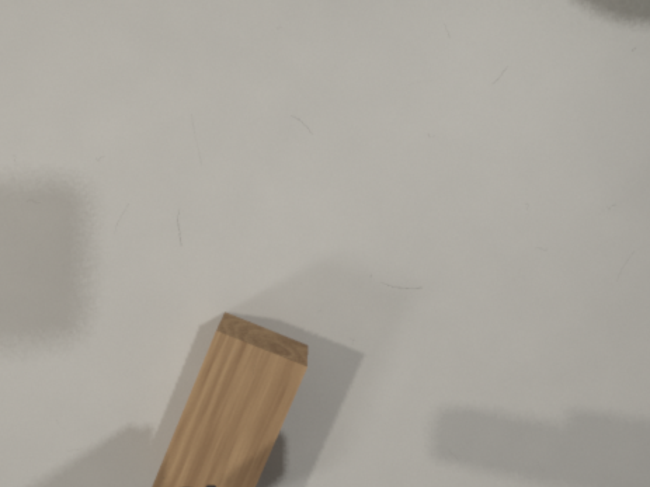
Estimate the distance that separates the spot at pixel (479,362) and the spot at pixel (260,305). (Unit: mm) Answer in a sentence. The spot at pixel (479,362) and the spot at pixel (260,305) are 75 millimeters apart.
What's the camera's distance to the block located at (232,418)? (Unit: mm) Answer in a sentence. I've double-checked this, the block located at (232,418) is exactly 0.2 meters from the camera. The block located at (232,418) has a depth from the camera of 200 millimeters.
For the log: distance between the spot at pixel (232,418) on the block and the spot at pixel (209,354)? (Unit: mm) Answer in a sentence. In the real scene, the spot at pixel (232,418) on the block and the spot at pixel (209,354) are separated by 21 millimeters, point to point.
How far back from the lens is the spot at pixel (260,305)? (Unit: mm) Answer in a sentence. The depth of the spot at pixel (260,305) is 215 millimeters.
